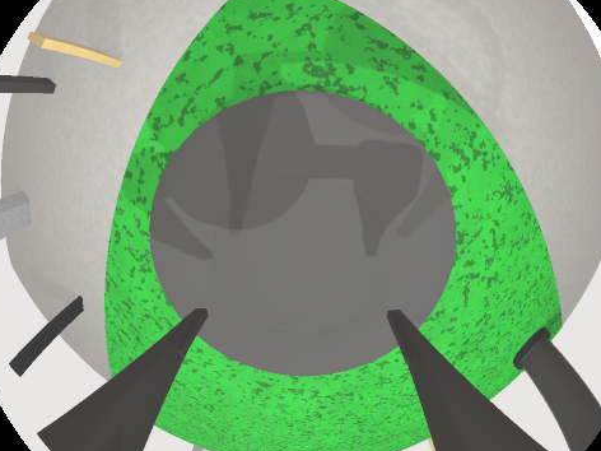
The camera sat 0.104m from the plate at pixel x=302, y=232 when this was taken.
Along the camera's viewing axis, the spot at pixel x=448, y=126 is 0.086m out.
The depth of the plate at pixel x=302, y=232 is 0.104m.
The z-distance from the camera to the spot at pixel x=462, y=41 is 0.509m.
